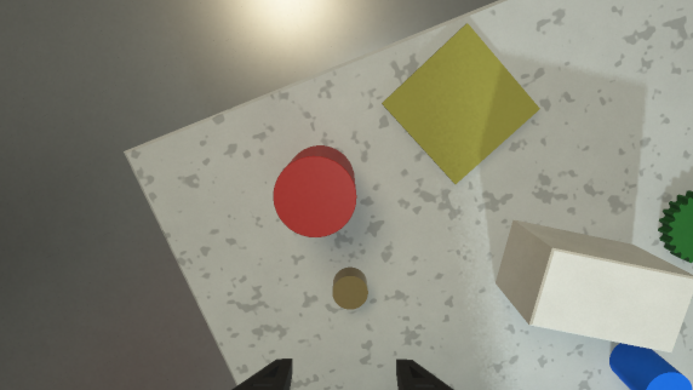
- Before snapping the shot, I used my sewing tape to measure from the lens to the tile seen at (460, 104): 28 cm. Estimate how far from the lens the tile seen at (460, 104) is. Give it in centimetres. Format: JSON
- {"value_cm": 28}
